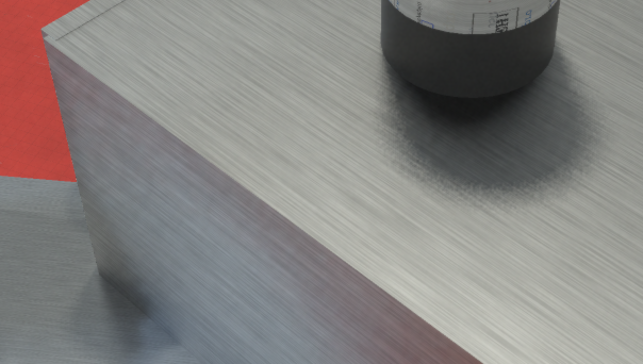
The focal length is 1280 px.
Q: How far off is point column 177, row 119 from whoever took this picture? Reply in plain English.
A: Roughly 62.3 cm from the viewpoint.
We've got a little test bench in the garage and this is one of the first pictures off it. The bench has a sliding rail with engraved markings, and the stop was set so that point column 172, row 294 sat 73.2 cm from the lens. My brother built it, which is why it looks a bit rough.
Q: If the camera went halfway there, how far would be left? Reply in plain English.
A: That would be 36.6 cm.
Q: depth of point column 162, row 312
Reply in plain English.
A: The camera is 76.1 cm from point column 162, row 312.
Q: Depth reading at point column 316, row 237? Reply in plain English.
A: The camera is 56.7 cm from point column 316, row 237.
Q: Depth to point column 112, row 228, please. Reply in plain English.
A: Depth: 74.7 cm.
